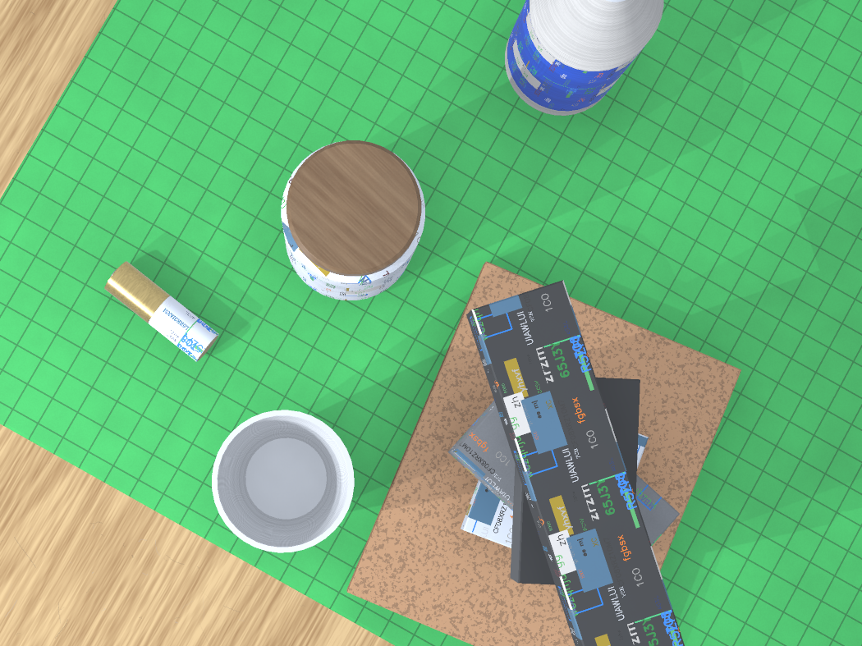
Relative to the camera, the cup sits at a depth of 105.5 centimeters.
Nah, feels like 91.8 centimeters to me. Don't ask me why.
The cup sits 105.5 centimeters from the camera.
